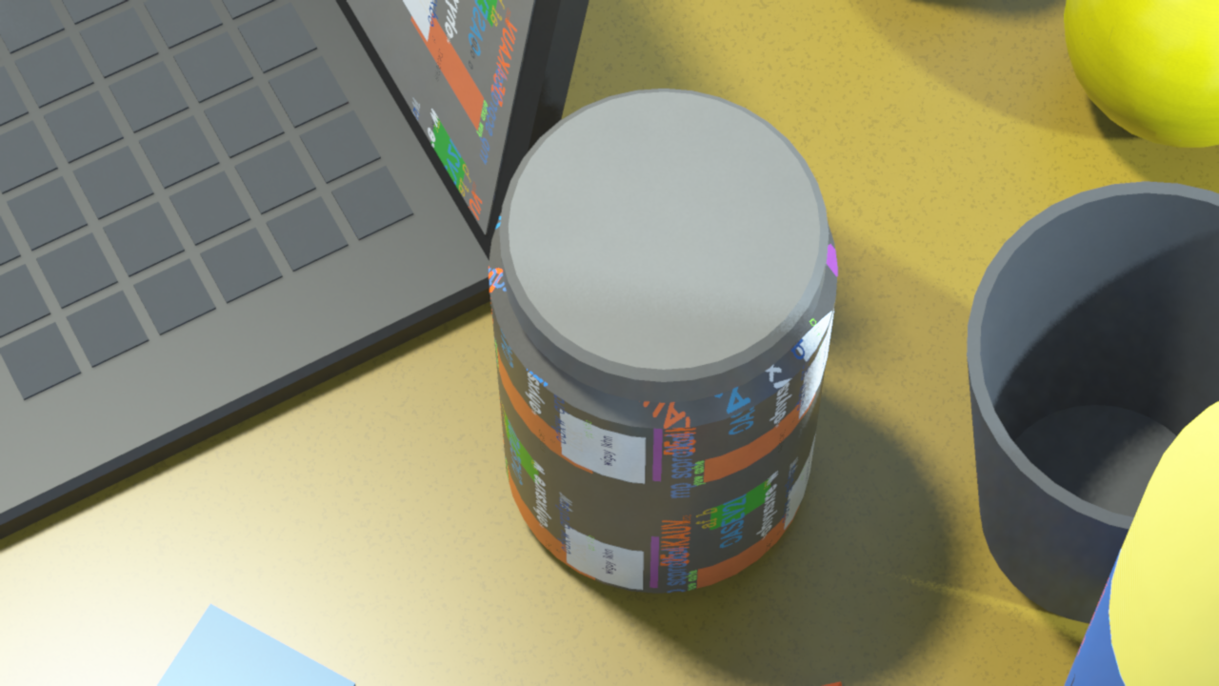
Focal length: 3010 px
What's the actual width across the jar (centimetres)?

7.6

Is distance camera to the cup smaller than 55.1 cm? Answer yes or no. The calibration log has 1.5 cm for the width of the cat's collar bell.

No

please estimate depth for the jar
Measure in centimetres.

64.3

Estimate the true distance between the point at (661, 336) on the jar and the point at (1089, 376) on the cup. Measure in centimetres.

16.1

